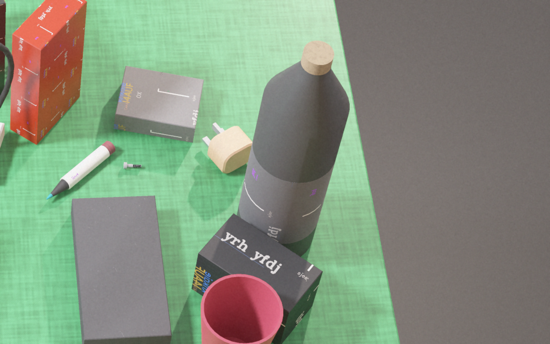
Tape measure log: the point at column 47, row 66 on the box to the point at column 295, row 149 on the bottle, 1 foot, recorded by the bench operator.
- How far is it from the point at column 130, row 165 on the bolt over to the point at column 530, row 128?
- It comes to 4.8 feet.
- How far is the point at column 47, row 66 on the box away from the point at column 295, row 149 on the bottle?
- Straight line: 1 foot.
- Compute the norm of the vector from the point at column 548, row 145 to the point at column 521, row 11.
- It comes to 1.1 feet.
